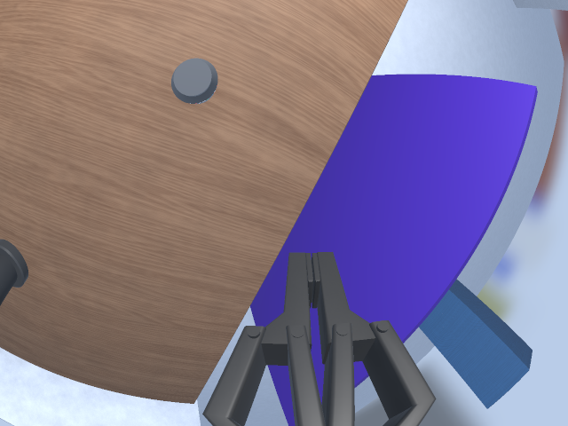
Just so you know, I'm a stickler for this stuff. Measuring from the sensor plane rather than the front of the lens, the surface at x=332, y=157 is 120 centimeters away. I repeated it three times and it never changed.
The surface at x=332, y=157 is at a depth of 120 centimeters.
